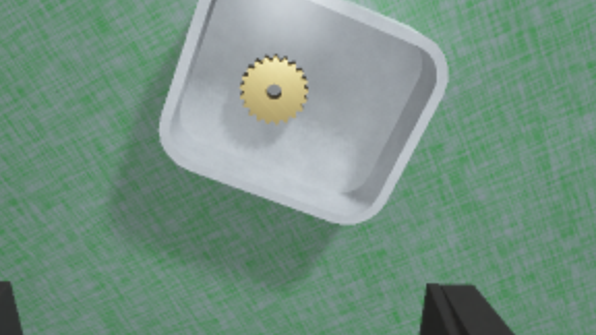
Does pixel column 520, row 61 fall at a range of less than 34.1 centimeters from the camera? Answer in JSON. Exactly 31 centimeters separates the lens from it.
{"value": true}

